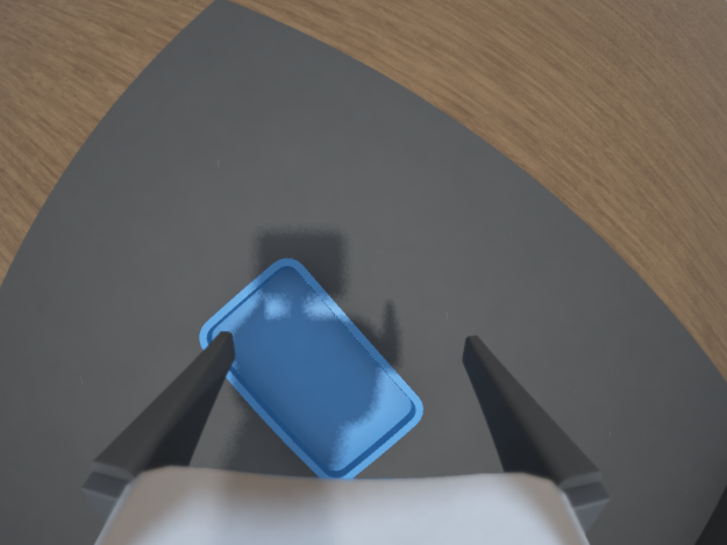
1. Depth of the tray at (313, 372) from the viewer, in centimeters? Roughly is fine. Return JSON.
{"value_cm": 36}
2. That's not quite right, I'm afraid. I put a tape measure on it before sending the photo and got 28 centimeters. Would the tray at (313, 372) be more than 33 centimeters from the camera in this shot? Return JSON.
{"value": false}
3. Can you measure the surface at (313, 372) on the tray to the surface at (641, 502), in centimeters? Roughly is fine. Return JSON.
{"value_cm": 42}
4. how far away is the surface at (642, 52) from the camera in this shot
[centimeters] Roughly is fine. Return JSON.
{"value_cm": 103}
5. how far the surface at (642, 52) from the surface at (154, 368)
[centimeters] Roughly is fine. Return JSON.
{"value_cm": 176}
